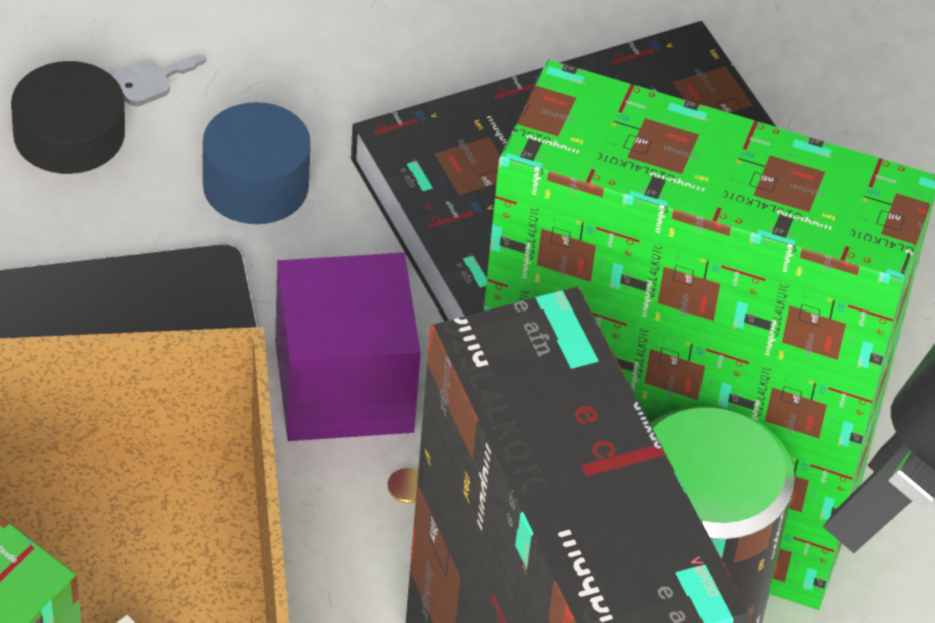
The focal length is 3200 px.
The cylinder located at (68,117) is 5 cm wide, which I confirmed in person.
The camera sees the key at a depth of 147 cm.
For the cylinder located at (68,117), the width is 5 cm.
